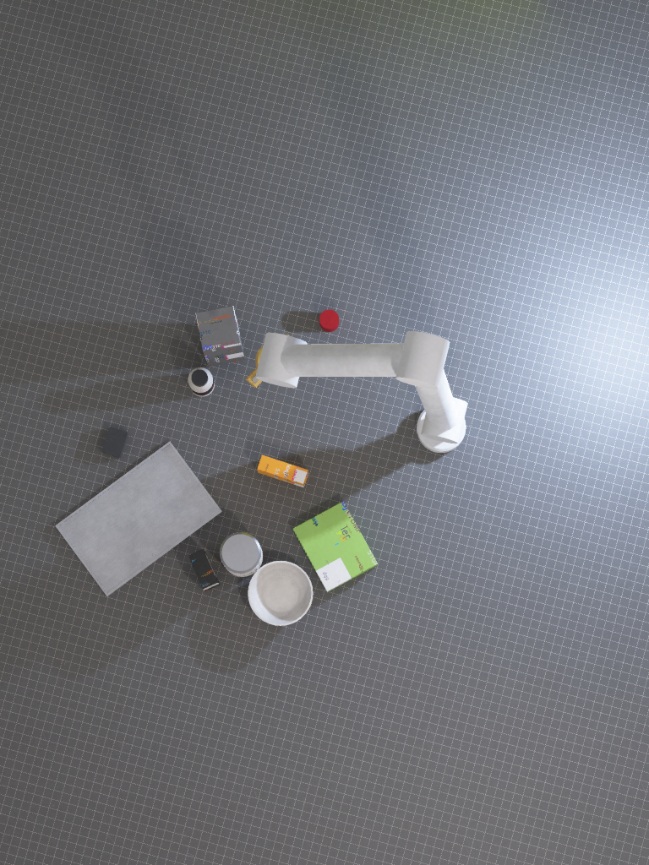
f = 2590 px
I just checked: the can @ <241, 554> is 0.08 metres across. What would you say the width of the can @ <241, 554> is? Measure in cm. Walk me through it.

Physical size = 8.0 cm (as stated)
There's nothing to calculate: the width is 8.0 cm.
